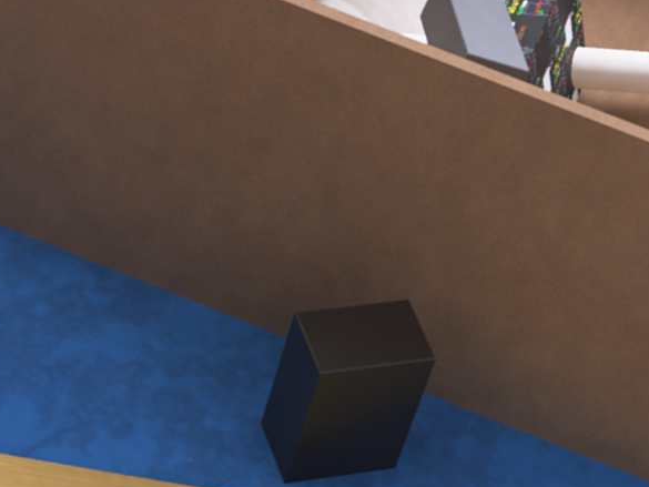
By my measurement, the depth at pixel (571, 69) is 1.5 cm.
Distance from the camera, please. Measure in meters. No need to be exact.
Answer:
Roughly 1.5 m. The 1.5 cm figure must have the wrong number or unit.
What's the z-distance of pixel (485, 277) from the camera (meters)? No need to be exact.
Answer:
1.3 m
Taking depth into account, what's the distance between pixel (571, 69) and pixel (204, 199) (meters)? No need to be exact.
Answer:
0.3 m
